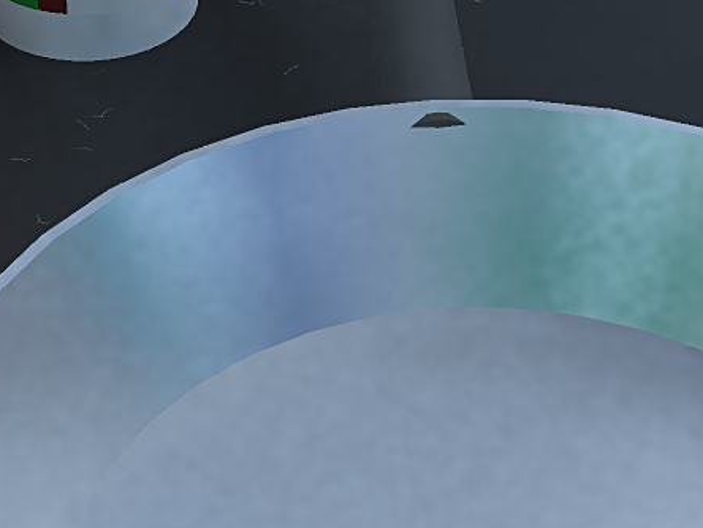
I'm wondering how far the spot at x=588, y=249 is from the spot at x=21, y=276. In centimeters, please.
13.6
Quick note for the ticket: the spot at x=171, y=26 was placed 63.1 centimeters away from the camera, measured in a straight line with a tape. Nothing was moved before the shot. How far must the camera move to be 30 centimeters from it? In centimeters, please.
33.1
